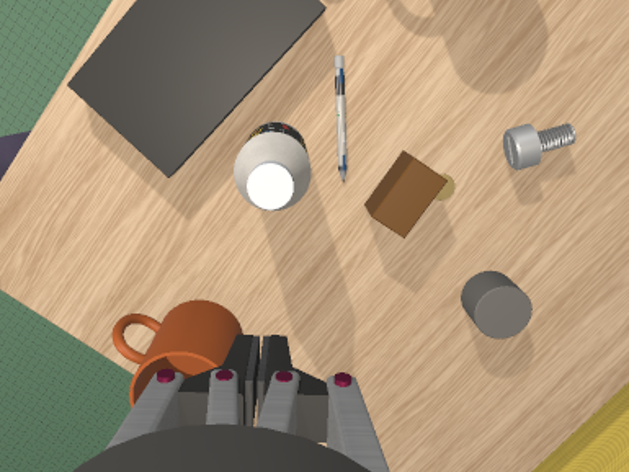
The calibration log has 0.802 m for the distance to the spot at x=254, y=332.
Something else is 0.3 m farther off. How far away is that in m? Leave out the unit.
1.102
